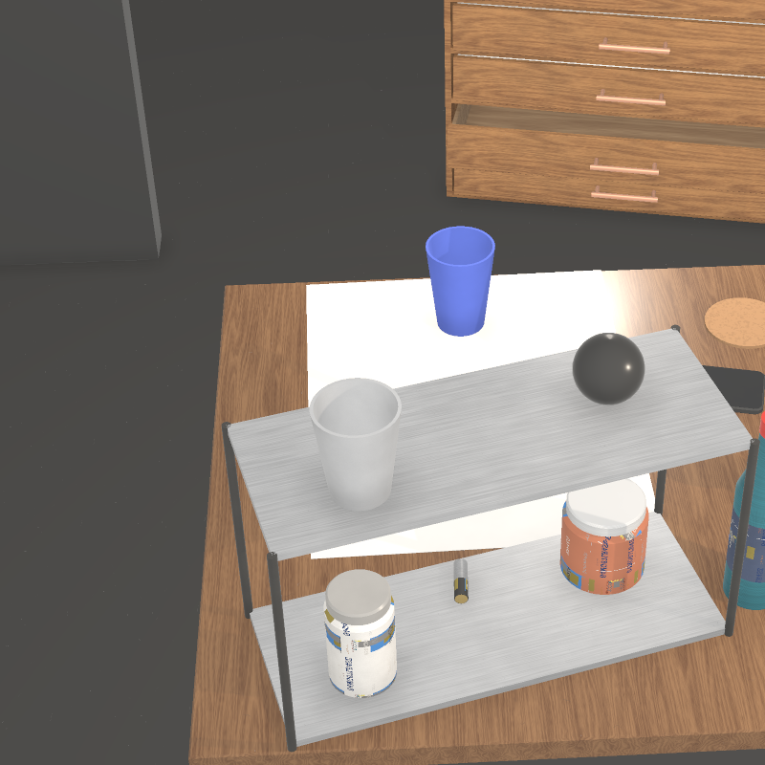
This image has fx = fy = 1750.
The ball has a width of 0.07 m.
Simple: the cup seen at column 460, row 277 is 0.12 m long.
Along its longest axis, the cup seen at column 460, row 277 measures 0.12 m.
